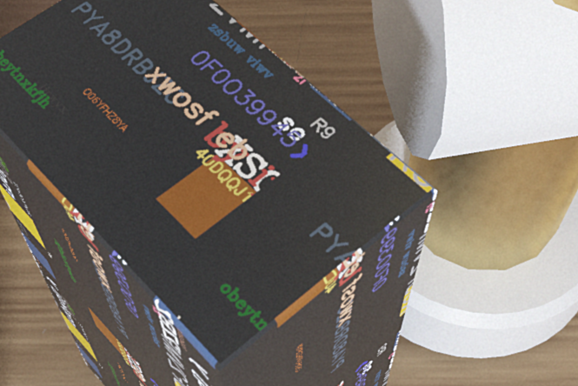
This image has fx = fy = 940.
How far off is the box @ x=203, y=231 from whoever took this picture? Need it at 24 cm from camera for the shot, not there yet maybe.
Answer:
Approximately 19 cm
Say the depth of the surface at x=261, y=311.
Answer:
Approximately 18 cm
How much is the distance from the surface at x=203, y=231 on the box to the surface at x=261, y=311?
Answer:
Approximately 2 cm
